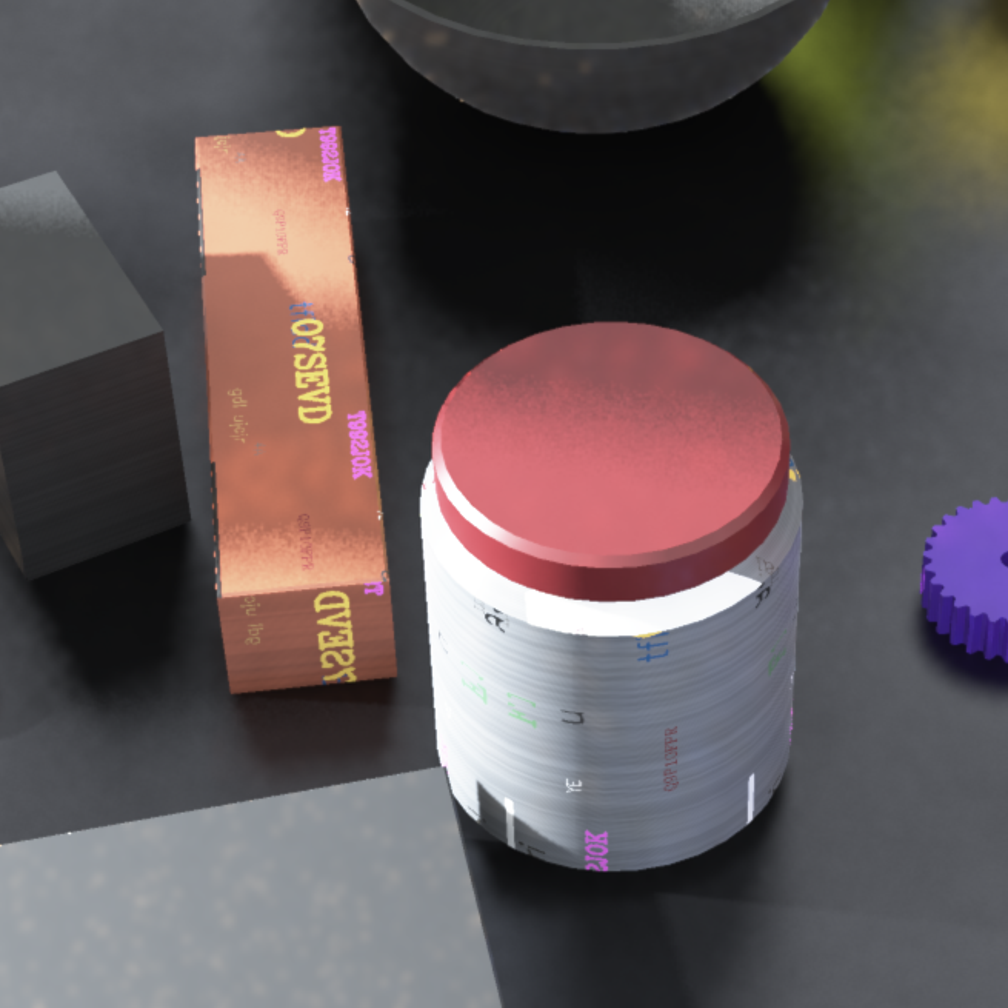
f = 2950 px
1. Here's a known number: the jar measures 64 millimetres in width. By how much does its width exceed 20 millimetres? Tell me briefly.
That comes to 44 millimetres.
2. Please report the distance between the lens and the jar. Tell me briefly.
Depth: 486 millimetres.
